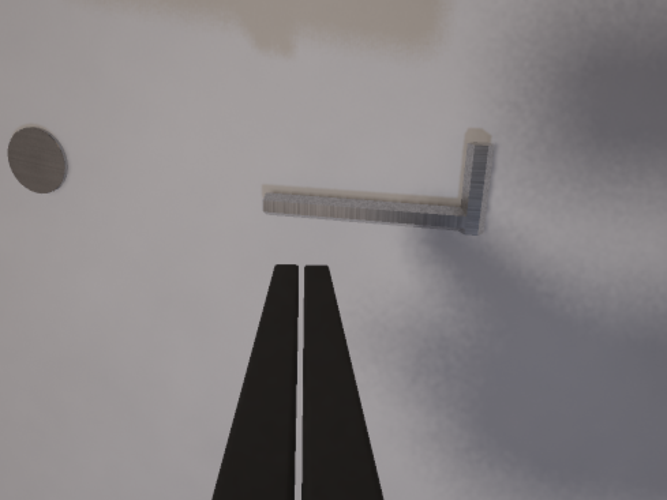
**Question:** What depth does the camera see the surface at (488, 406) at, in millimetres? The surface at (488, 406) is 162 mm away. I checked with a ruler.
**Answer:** 162 mm

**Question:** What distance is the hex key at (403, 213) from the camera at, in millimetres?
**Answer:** 142 mm

